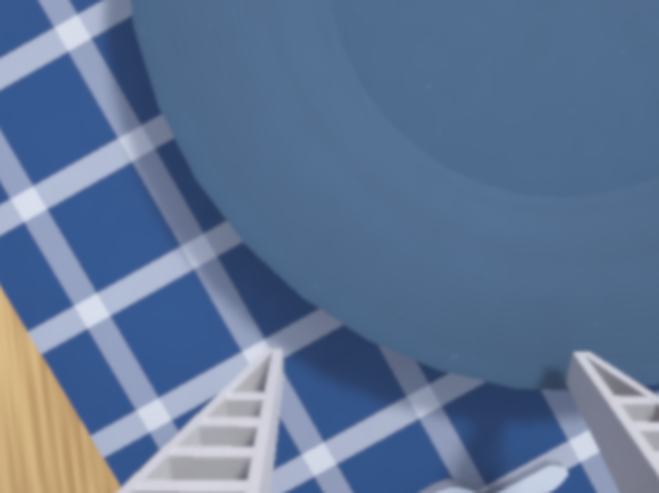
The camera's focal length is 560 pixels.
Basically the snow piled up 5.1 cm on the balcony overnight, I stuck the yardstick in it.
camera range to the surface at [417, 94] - 13.2 cm
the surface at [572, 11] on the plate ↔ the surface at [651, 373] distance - 8.6 cm
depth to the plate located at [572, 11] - 12.9 cm
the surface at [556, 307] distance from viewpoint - 13 cm
